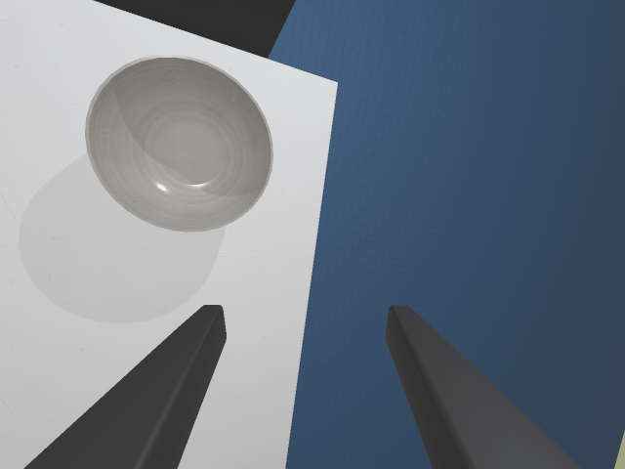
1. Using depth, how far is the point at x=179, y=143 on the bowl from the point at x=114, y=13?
6.1 in
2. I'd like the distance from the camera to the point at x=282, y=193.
16.8 in
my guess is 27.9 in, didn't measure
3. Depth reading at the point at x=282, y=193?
16.8 in
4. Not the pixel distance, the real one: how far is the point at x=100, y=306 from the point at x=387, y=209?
49.8 in
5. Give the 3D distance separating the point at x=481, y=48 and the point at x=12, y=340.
81.6 in
